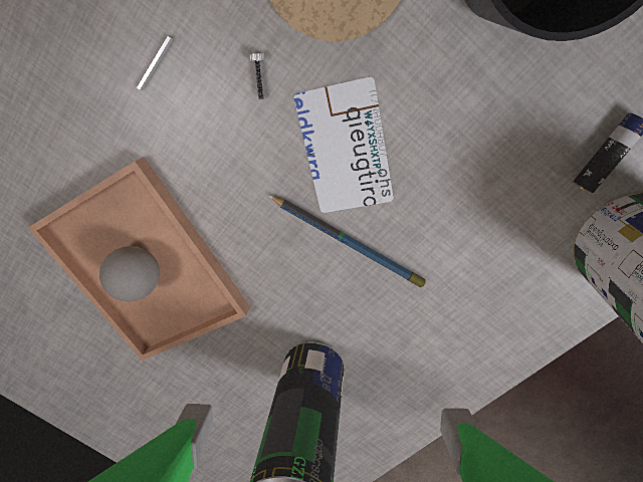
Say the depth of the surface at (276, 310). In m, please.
0.359
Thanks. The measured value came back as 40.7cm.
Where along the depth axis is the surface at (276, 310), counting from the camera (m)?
0.407
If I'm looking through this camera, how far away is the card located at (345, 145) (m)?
0.332
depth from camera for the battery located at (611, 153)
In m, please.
0.299
